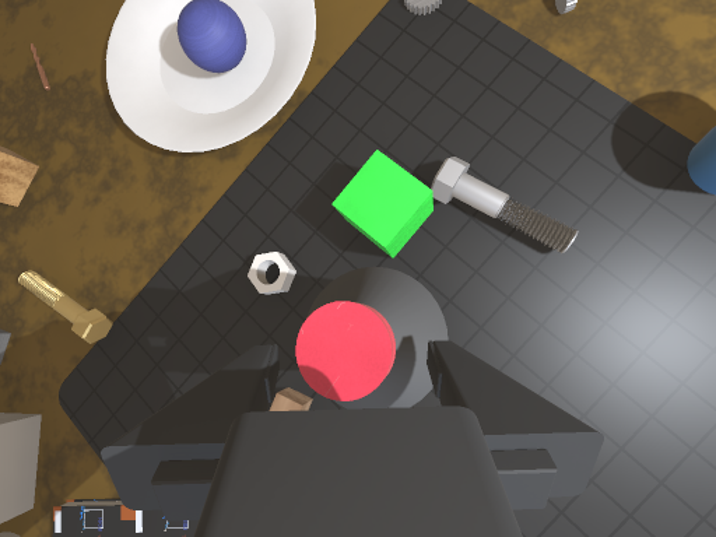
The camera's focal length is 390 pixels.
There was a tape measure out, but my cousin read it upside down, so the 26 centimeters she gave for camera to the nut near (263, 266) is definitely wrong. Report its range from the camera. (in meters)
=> 0.327 m
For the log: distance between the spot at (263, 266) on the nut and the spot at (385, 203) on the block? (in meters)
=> 0.123 m
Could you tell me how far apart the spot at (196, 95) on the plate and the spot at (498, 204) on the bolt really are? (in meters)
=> 0.295 m
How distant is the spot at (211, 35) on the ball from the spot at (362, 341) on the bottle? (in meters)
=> 0.313 m
